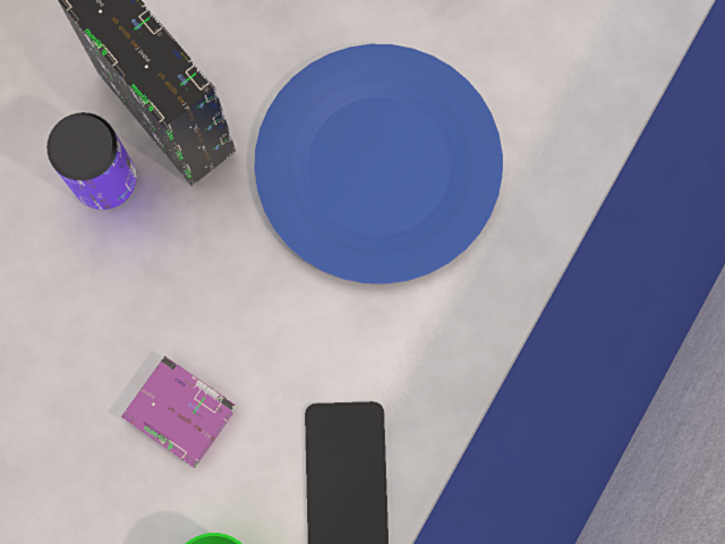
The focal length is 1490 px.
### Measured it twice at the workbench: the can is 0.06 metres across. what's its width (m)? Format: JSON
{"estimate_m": 0.06}

